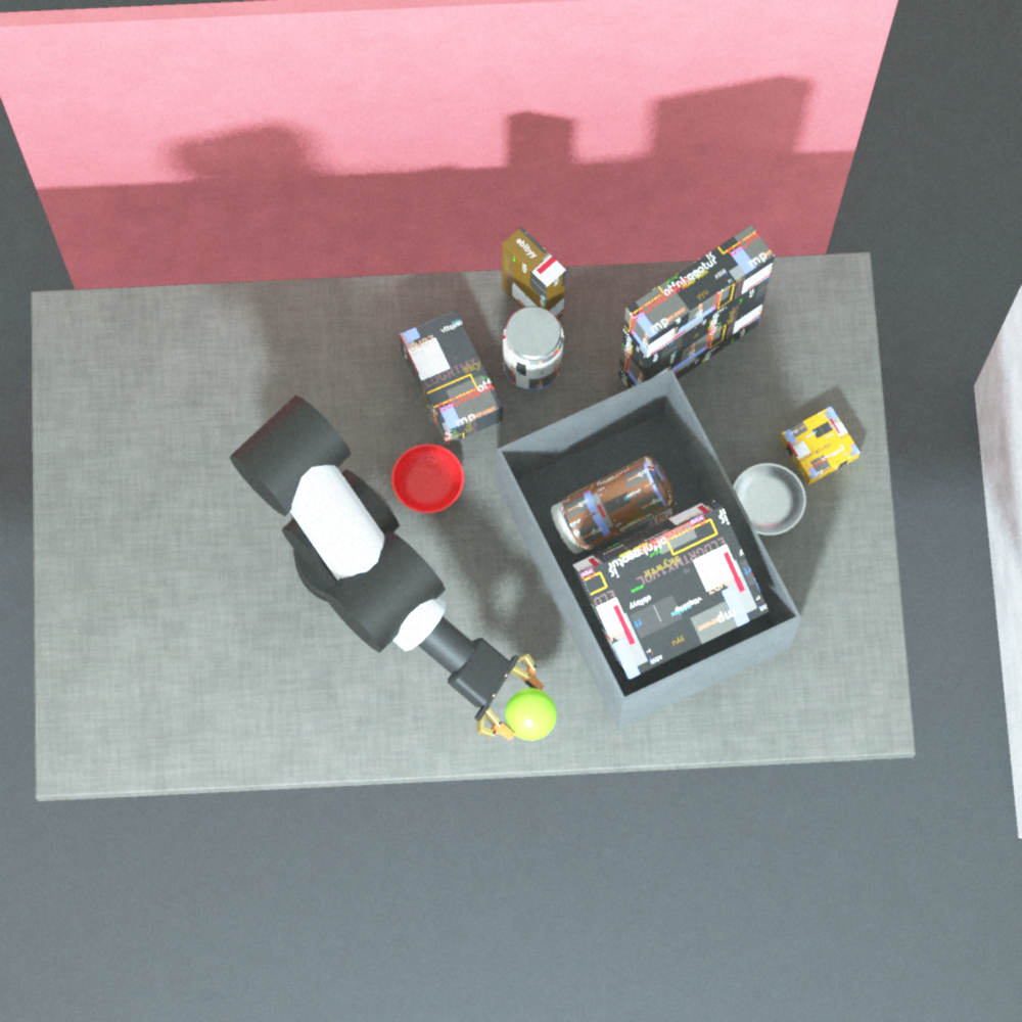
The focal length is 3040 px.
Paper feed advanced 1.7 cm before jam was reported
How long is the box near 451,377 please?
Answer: The span of the box near 451,377 along its longest direction is 17 cm.
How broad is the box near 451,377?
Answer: The box near 451,377 measures 9 cm across.
